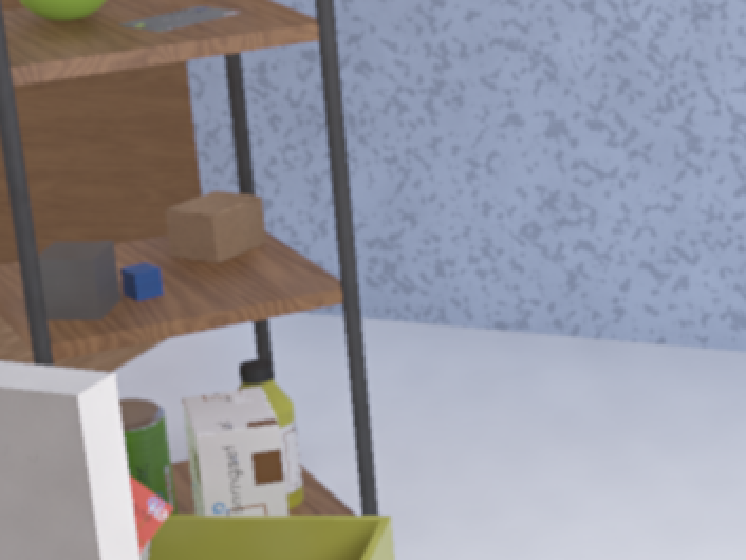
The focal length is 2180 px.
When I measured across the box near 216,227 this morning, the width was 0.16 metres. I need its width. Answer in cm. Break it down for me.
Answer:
True size ≈ 16.0 cm (from the question)
Answer: 16.0 cm
